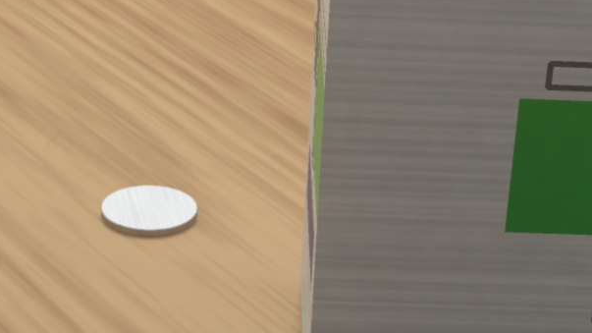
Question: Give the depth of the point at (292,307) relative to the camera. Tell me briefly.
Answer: The depth is 42.2 cm.

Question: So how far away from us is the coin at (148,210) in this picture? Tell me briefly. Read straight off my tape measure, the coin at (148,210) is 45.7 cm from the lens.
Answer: 45.7 cm, going by the figure you gave.

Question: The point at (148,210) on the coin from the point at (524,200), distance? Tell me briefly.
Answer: It comes to 12.9 cm.

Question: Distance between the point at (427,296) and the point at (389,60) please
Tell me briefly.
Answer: Straight line: 5.1 cm.

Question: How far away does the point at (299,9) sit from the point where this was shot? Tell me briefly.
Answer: 58.9 cm from the camera.

